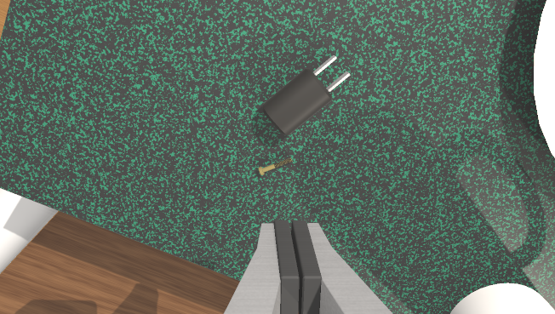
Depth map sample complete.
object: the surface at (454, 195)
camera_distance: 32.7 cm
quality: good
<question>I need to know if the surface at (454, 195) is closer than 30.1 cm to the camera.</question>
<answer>No.</answer>
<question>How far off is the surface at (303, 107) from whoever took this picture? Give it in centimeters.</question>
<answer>26.8 cm.</answer>
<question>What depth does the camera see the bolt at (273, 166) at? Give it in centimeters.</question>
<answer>30.3 cm.</answer>
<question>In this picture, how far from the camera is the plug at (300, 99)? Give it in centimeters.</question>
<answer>26.5 cm.</answer>
